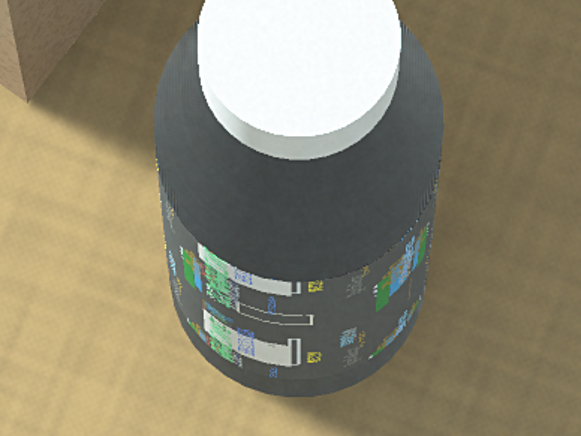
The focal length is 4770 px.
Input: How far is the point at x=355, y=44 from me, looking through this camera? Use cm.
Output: 70.2
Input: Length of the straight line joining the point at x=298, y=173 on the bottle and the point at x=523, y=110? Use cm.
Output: 13.7
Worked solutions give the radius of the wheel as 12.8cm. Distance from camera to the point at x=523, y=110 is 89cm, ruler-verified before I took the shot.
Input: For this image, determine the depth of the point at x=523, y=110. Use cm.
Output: 89
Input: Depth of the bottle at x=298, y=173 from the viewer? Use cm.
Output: 75.3
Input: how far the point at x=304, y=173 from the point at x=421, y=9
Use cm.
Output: 14.7
